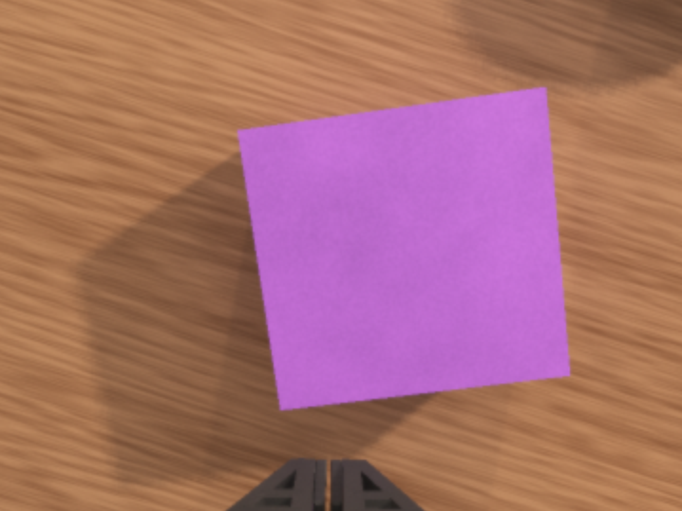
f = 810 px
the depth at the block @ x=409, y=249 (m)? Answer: 0.152 metres
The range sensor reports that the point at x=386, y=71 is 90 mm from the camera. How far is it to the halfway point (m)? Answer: 0.045 metres
